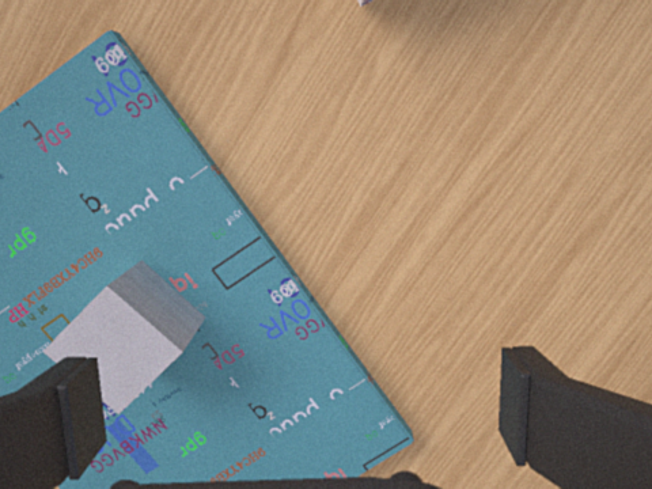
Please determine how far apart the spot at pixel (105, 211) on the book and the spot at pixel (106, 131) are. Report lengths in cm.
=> Straight line: 3.5 cm.
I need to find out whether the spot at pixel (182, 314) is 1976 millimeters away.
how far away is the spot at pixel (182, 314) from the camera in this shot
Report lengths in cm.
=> 25.2 cm, roughly.
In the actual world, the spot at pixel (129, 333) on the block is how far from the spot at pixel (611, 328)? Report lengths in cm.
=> Roughly 22.2 cm.
